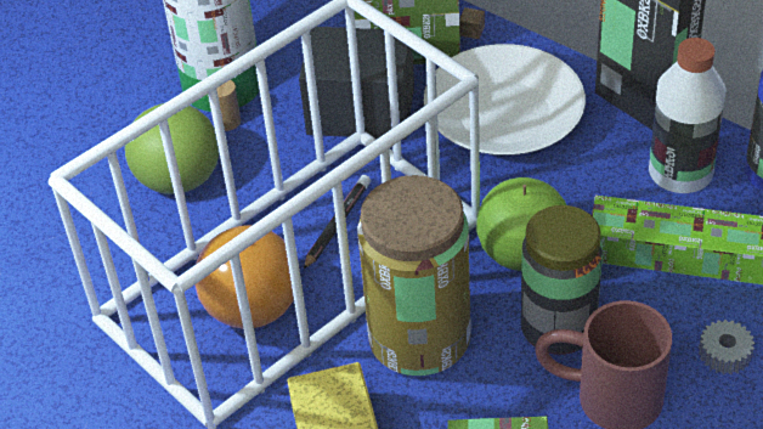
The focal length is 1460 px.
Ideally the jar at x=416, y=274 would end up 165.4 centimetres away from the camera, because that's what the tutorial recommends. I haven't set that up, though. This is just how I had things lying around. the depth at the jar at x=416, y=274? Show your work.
Real size ≈ 7.9 cm
Opposite edges: (362, 276), (468, 274)
Size in pixels = √((468 - 362)² + (276 - 274)²) = 106 px
Depth = focal length · real size / size in pixels = 1460 · 7.9 / 106 = 108.8 cm
